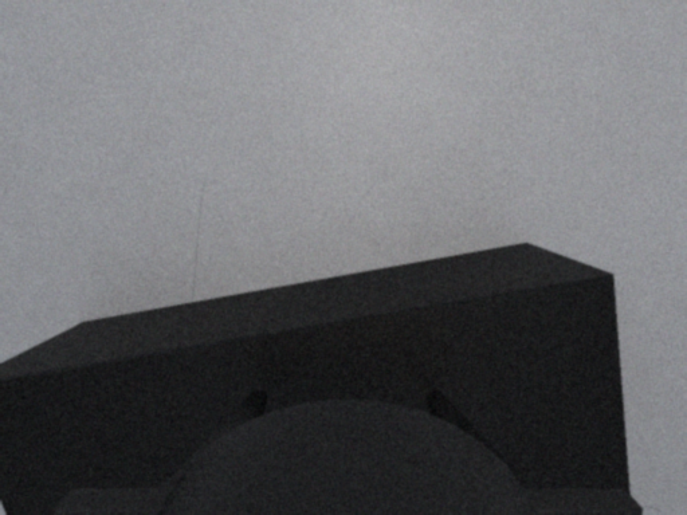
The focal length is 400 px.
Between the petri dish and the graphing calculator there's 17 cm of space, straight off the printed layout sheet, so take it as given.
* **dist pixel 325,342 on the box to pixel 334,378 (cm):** 1.4
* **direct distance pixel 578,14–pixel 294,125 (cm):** 13.7
